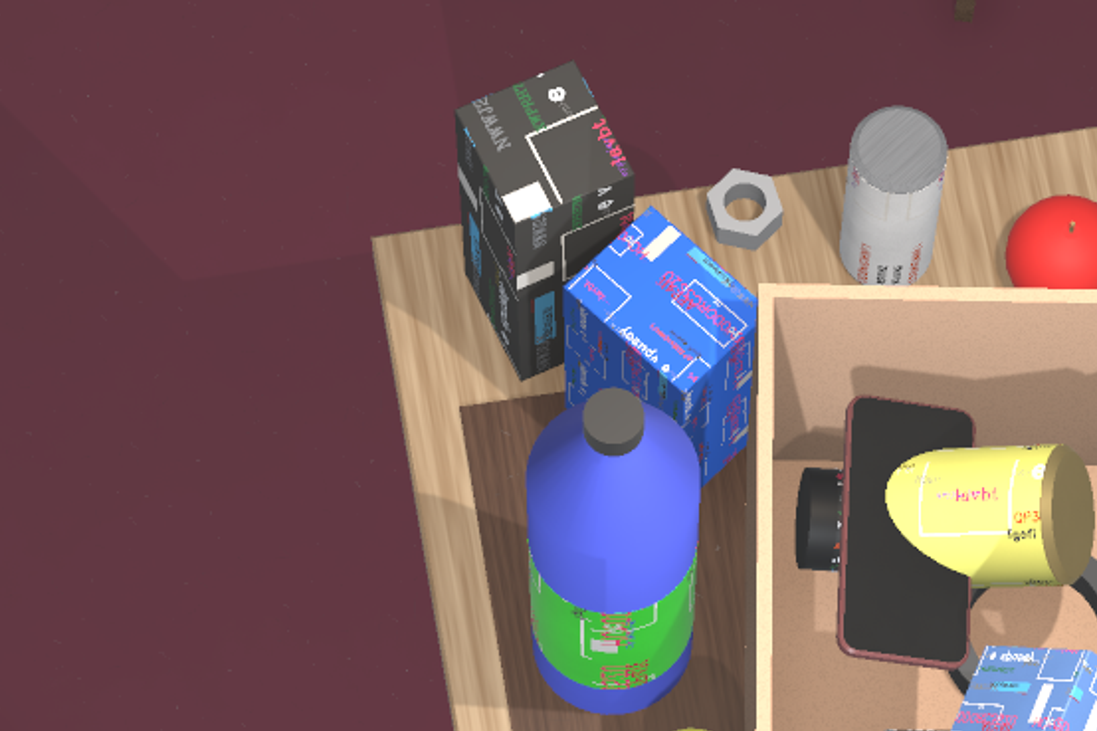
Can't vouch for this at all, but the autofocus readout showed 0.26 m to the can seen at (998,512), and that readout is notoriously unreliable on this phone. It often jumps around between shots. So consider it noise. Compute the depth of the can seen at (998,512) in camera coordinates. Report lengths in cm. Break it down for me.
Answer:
Real size ≈ 7.2 cm
Opposite edges: (988, 448), (992, 587)
Apparent size = √((992 − 988)² + (587 − 448)²) = 139 px
Focal length ≈ 4660 px
Distance from the camera = focal length × real size / apparent size = 4660 × 7.2 / 139 = 241.4 cm
